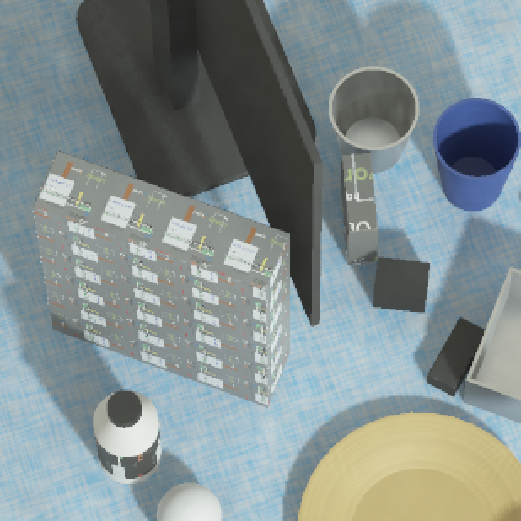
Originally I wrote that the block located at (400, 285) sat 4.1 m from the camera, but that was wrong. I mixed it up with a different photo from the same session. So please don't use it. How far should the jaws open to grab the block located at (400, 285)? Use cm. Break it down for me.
Distance from the camera ≈ 359.2 cm
Edges: (374, 281), (426, 287)
Apparent size = √((426 − 374)² + (287 − 281)²) = 52 px
Focal length ≈ 4010 px
Physical size = distance from the camera × apparent size / focal length = 359.2 × 52 / 4010 = 4.7 cm
